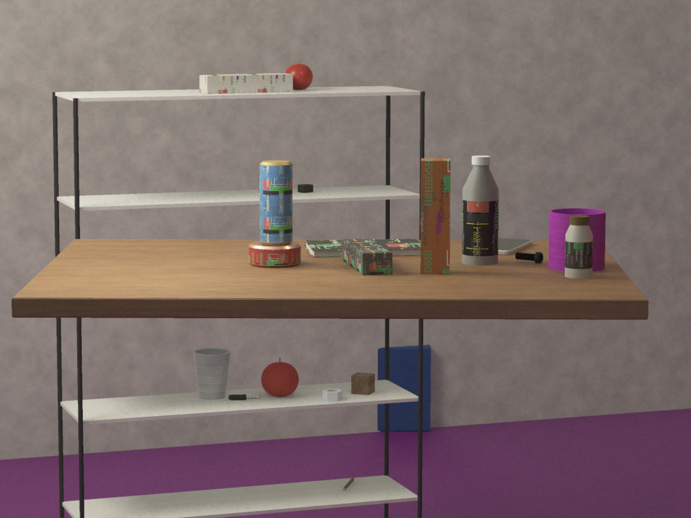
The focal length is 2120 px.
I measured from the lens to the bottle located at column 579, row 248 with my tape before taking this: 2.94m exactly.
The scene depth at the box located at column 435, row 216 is 2.97m.
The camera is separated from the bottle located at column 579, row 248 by 2.94m.
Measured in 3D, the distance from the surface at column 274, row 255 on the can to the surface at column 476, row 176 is 0.31m.
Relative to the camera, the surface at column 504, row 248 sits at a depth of 3.2m.
